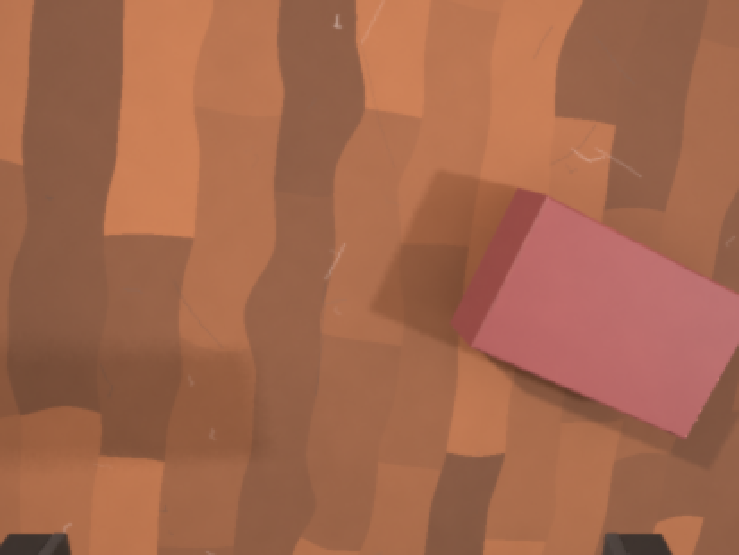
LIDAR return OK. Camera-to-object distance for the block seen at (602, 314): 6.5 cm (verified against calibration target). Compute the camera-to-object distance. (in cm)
6.5 cm.
